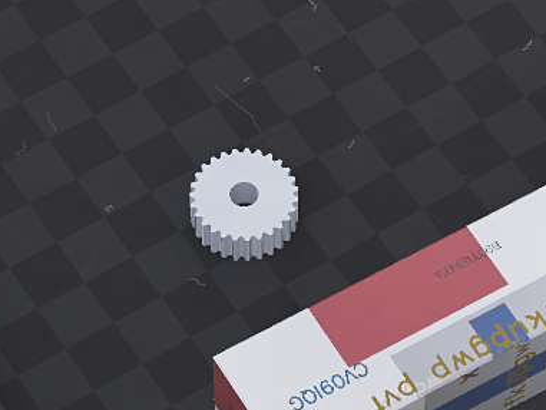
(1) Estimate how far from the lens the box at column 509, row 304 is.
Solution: 39.5 inches
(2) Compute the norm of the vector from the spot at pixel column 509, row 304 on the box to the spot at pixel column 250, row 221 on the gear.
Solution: 3.8 inches
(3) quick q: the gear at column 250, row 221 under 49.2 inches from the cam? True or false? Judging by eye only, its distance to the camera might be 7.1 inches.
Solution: true
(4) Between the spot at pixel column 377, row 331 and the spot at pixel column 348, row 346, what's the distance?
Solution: 0.4 inches
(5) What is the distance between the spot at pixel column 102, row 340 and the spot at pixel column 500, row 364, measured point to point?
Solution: 5.2 inches
